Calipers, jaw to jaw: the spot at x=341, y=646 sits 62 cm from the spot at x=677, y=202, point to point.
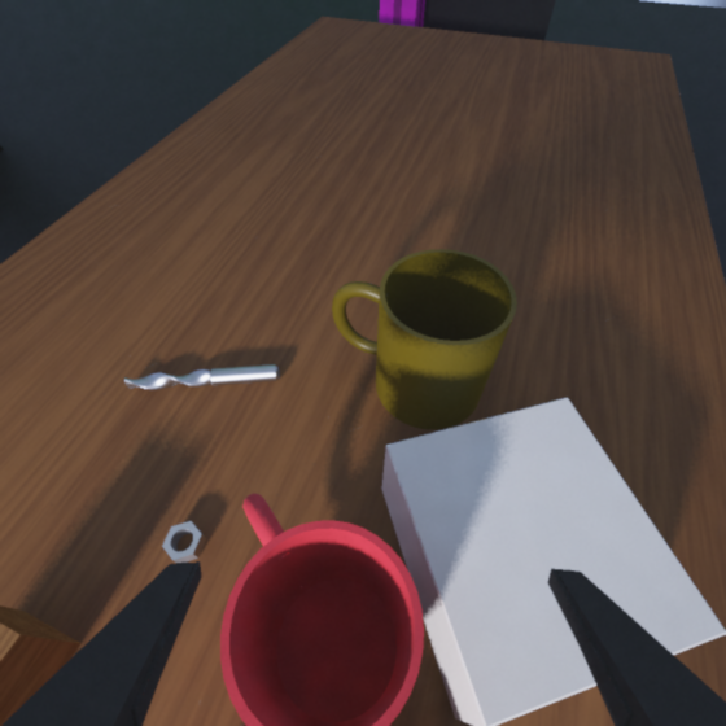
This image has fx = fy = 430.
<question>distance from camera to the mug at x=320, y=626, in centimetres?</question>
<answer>around 25.9 centimeters</answer>
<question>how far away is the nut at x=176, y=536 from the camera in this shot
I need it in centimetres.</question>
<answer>around 28.9 centimeters</answer>
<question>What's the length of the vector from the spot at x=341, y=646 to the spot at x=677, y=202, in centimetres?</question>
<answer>62 centimeters</answer>
